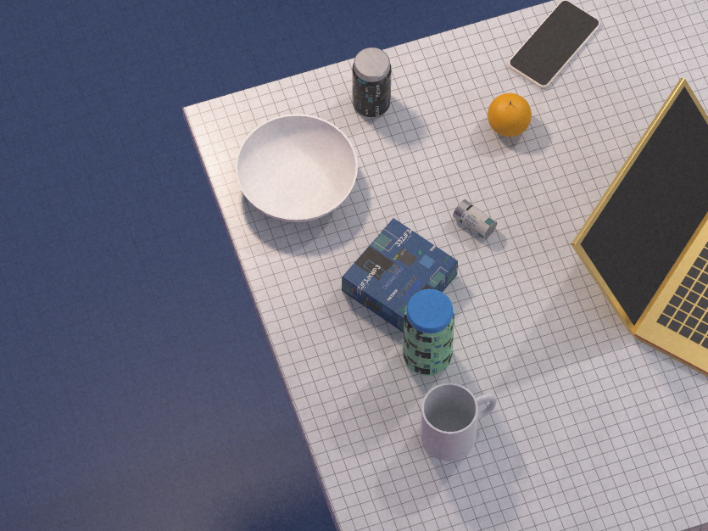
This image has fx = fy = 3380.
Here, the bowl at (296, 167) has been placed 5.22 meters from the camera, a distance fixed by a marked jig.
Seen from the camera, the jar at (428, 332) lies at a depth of 4.93 meters.
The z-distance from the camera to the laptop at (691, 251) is 5.14 meters.
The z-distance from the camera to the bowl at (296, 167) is 5.22 meters.
